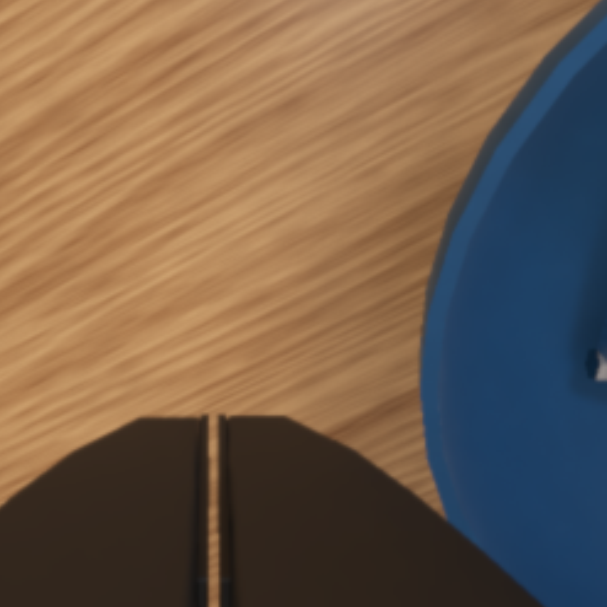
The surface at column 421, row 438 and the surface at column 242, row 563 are 158 mm apart.
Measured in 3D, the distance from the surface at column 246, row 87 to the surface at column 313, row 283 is 49 mm.
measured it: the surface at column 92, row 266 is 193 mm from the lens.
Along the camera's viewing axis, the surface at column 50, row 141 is 179 mm out.
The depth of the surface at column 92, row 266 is 193 mm.
